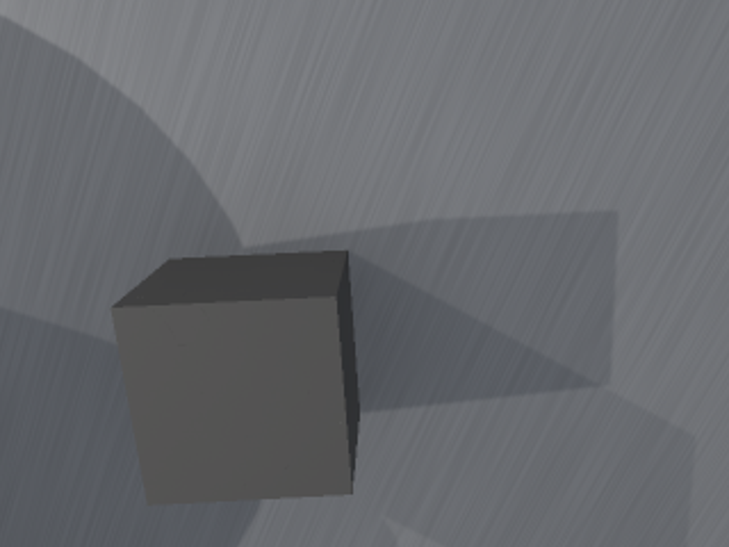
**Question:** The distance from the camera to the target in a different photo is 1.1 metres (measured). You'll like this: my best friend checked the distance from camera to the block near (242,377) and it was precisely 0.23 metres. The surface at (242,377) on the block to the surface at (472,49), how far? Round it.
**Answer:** About 0.13 metres

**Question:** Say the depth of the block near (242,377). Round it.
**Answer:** 0.23 metres

